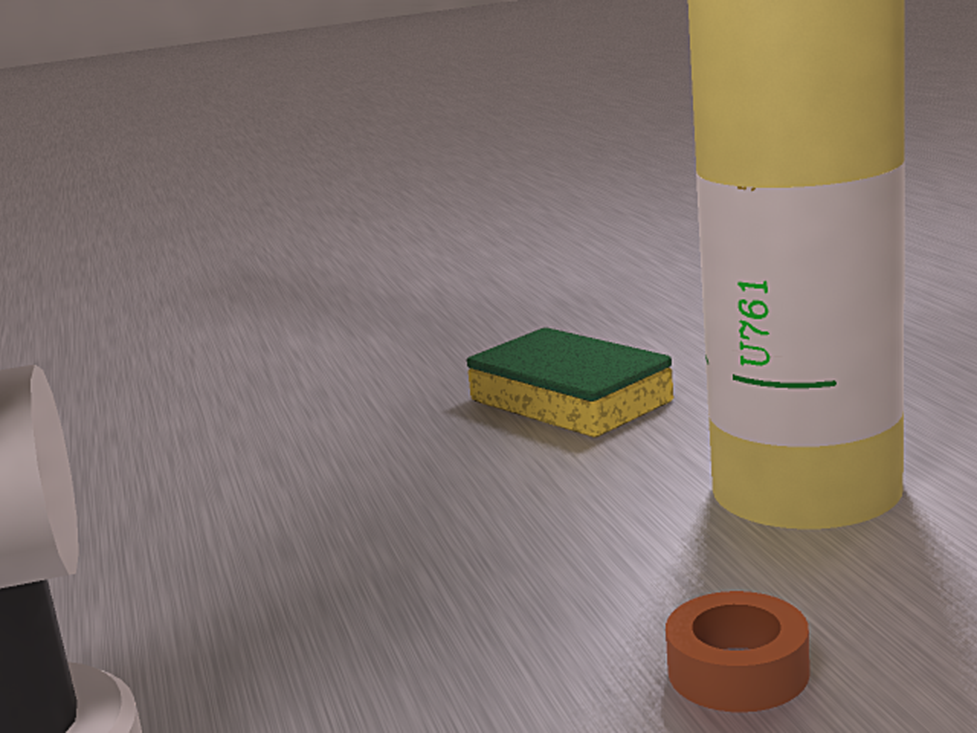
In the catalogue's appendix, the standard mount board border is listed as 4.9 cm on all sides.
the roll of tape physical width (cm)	4.9
